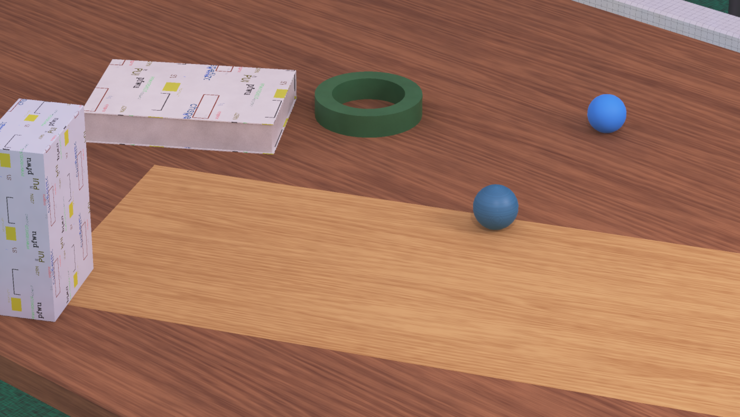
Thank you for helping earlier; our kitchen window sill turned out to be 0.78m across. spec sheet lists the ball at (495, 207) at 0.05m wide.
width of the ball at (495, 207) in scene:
0.05m
